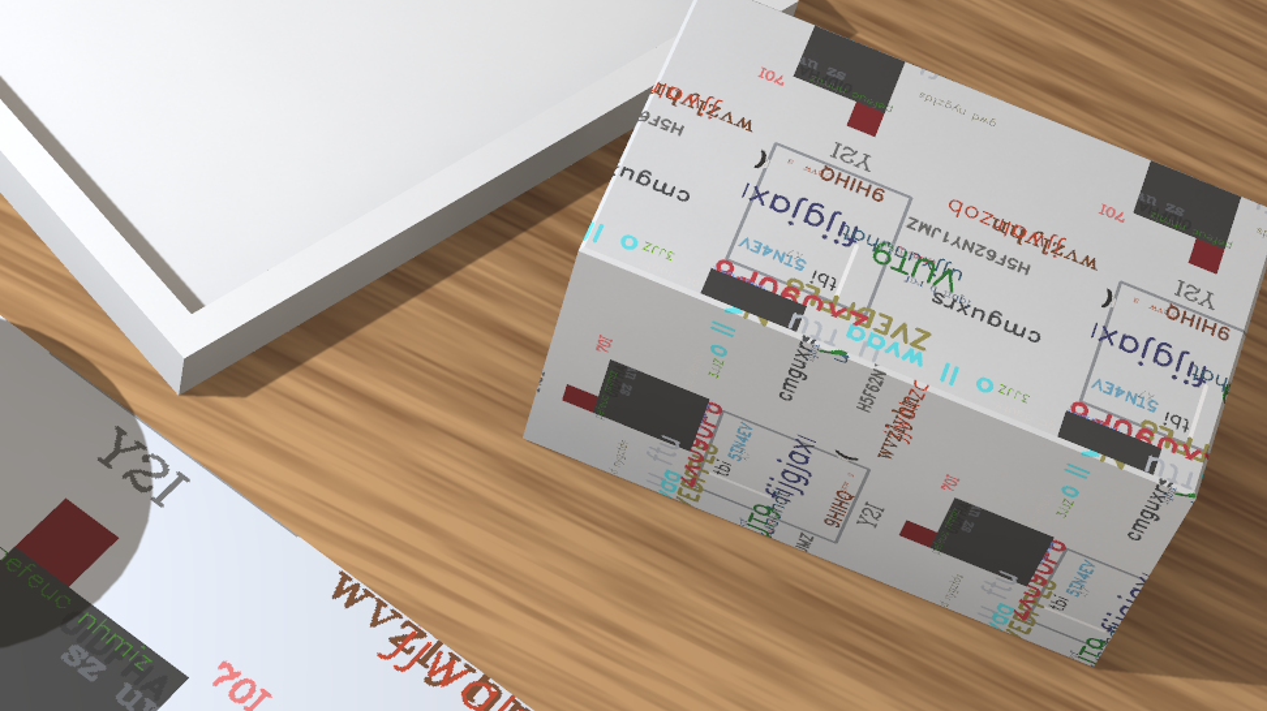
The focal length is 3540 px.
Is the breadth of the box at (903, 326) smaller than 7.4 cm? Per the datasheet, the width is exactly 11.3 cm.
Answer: no
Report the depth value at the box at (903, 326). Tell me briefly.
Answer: In camera coordinates, the box at (903, 326) has a depth of 61 cm.
